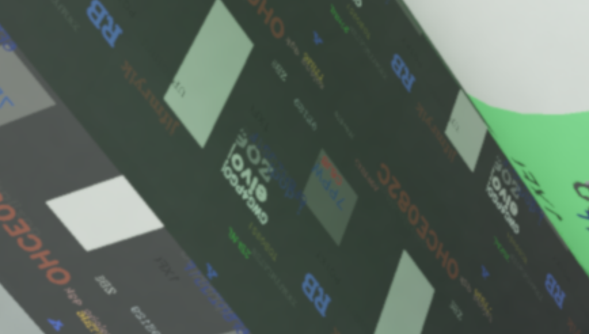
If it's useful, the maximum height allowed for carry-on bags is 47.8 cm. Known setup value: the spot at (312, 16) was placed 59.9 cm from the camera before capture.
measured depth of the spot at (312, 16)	59.9 cm
